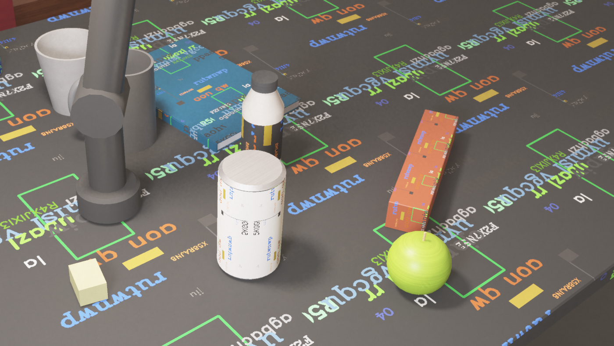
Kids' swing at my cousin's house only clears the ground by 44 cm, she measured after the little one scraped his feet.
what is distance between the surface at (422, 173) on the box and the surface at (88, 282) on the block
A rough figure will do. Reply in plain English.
Around 39 cm, point to point.

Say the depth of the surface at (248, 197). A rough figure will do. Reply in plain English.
The depth is 80 cm.

